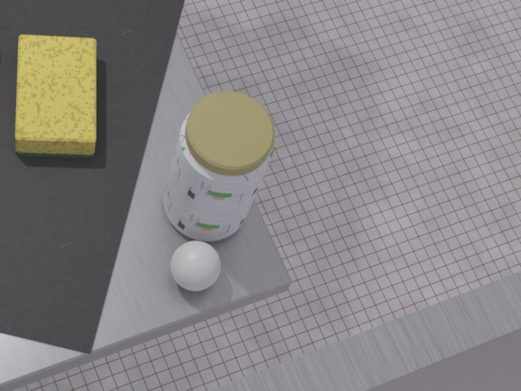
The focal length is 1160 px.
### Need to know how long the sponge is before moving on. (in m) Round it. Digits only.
0.11

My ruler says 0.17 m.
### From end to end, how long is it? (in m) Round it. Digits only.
0.17

